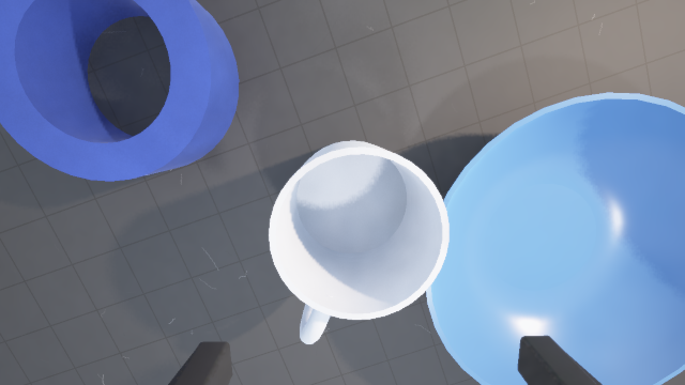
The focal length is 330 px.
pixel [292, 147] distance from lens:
22 centimetres.
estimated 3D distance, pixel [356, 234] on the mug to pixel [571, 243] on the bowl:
15.1 centimetres.
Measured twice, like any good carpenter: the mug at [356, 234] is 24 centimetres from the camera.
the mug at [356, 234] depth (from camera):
24 centimetres.
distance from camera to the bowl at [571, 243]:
24.4 centimetres.
